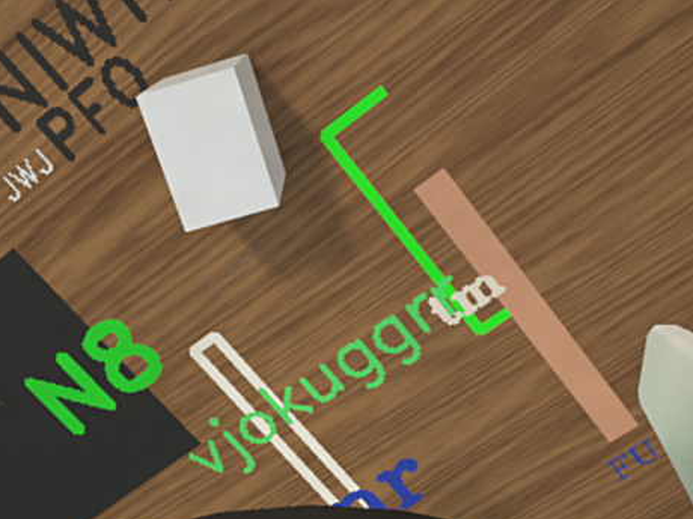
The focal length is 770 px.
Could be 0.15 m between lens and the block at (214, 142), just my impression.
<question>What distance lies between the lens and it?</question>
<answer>roughly 0.204 m</answer>
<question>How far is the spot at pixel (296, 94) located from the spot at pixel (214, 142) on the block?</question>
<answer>roughly 0.042 m</answer>
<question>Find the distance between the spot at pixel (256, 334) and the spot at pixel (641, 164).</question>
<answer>roughly 0.136 m</answer>
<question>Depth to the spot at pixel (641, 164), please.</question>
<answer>roughly 0.245 m</answer>
